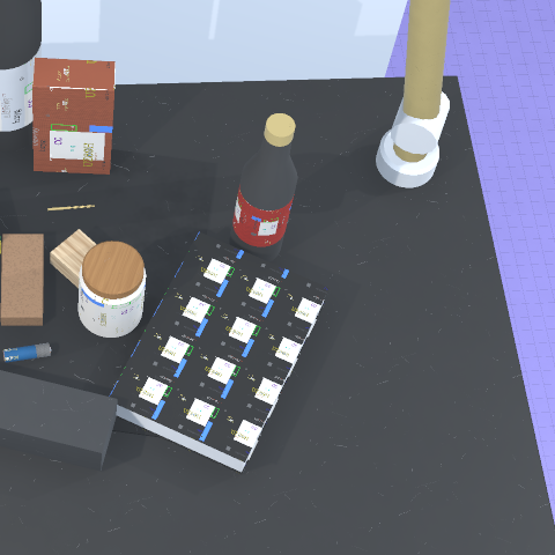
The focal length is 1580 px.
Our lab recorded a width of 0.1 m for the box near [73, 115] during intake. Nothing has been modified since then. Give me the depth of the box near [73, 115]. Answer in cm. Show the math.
Real size ~ 10.0 cm (given)
Edges: (33, 114), (113, 117)
Apparent size = sqrt((113 - 33)**2 + (117 - 114)**2) = 80 px
Depth = focal length * real size / apparent size = 1580 * 10.0 / 80 = 197.5 cm
